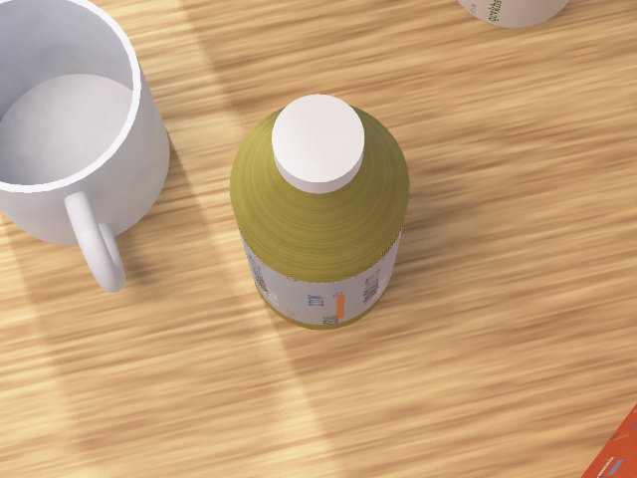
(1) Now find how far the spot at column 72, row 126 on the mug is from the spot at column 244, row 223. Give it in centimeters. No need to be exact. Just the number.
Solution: 17
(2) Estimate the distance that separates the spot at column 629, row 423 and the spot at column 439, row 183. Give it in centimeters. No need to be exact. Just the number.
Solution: 14
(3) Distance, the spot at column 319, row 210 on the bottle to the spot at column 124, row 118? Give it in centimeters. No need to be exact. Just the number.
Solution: 20
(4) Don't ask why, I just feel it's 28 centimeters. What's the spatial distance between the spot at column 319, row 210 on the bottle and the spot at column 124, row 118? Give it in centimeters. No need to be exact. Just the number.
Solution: 20
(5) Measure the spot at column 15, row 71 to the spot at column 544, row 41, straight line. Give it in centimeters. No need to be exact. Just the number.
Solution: 25
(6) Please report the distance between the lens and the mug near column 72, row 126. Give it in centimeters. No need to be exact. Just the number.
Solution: 57
